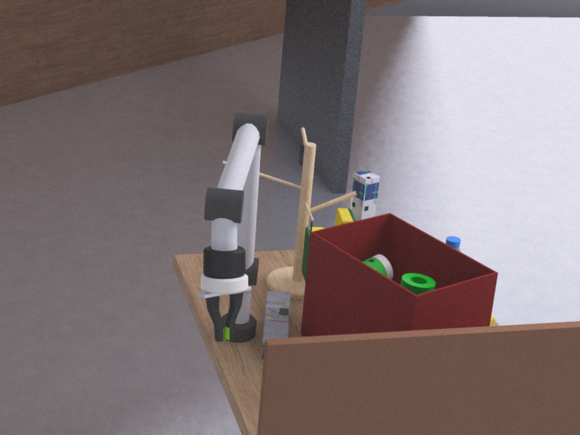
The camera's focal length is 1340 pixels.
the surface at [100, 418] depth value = 3.46 meters.
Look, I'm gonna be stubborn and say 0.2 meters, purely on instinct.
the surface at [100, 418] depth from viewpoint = 3.46 meters.
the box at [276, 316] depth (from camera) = 2.6 meters.
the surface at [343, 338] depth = 2.13 meters.
